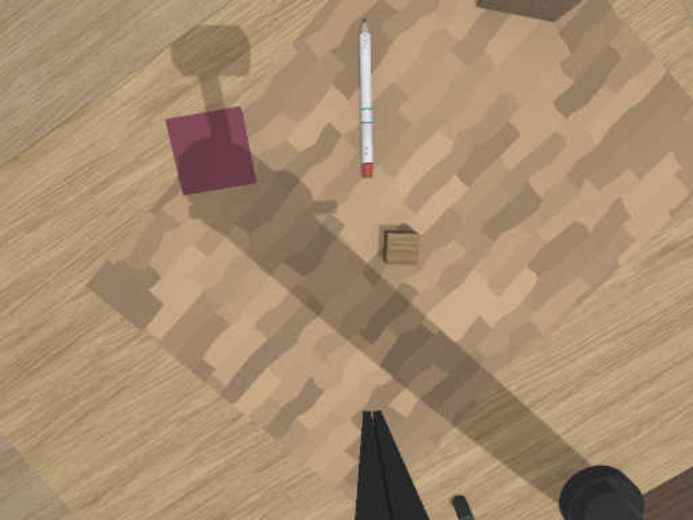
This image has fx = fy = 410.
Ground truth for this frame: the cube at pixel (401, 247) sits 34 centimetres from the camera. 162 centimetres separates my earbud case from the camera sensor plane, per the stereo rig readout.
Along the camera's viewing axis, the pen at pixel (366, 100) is 34 centimetres out.
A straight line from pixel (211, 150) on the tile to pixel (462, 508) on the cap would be 40 centimetres long.
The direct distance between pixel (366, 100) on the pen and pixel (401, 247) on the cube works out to 12 centimetres.
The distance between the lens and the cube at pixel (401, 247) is 34 centimetres.
